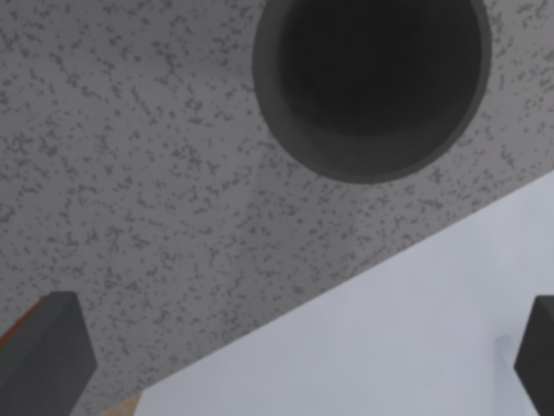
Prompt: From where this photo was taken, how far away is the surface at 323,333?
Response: About 150.3 cm

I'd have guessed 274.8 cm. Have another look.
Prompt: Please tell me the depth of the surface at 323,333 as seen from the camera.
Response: About 150.3 cm

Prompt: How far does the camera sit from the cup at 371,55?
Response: About 22.1 cm

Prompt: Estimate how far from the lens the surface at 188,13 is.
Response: About 22.1 cm

